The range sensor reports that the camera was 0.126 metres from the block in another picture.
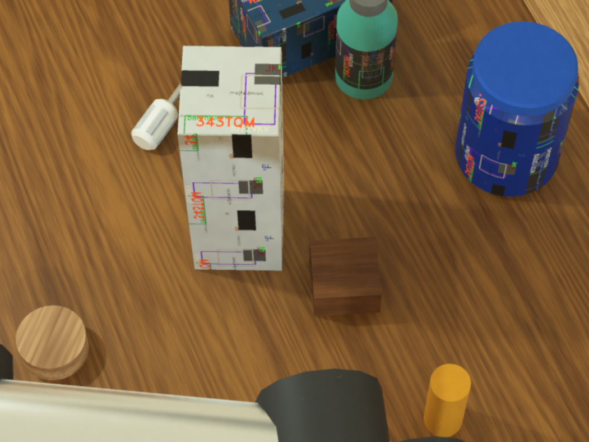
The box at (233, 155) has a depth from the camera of 1.104 metres.
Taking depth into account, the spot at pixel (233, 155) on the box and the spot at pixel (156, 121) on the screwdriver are 0.203 metres apart.
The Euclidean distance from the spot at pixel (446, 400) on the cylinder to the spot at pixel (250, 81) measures 0.261 metres.
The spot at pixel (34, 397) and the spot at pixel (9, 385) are 0.02 metres apart.
